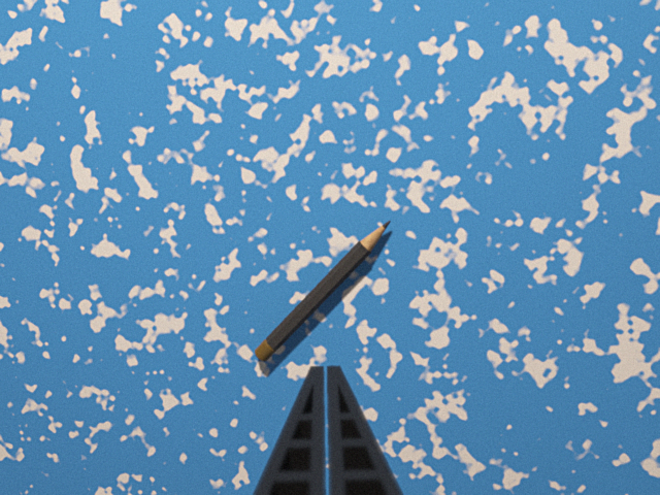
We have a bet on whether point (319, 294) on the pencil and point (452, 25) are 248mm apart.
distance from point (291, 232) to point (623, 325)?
150mm
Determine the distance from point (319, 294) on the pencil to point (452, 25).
128mm
